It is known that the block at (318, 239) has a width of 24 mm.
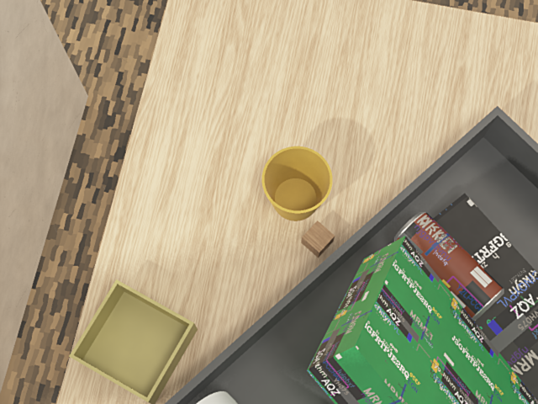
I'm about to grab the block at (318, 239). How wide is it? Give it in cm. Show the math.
Real size = 2.4 cm (from the question)
There's nothing to calculate: the width is 2.4 cm.
